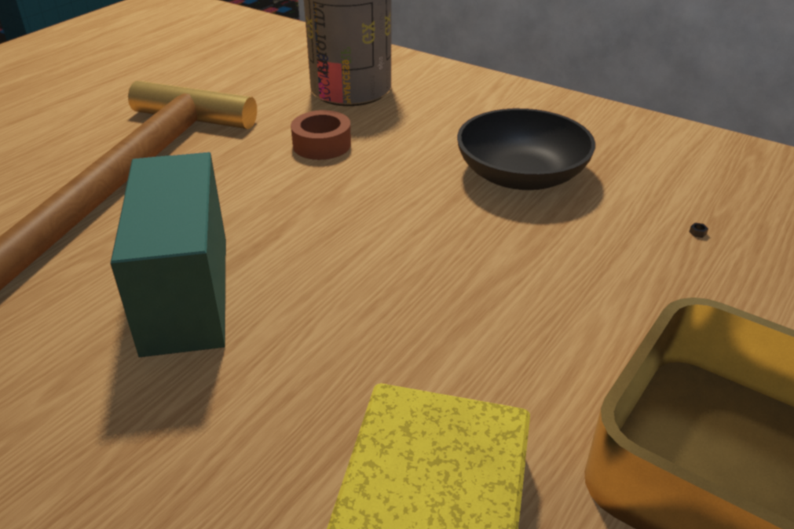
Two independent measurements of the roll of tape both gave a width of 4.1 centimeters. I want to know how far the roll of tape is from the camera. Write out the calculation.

Physical span: about 4.1 cm, as given
Endpoints: (291, 135), (350, 135)
Span in pixels = 350 - 291 = 59 px
Focal length: about 730 px
Distance from the camera = focal length * physical span / span in pixels = 730 * 4.1 / 59 = 50.7 cm
